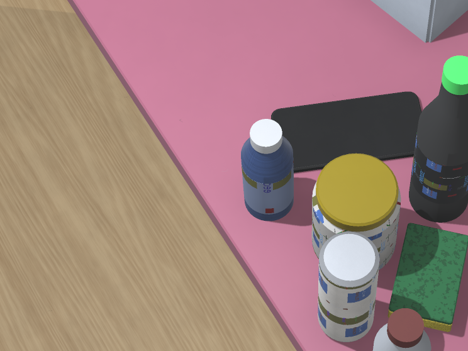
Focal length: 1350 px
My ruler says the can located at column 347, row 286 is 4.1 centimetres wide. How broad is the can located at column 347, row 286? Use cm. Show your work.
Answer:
Physical span ≈ 4.1 cm (your figure)
So the width is 4.1 cm.
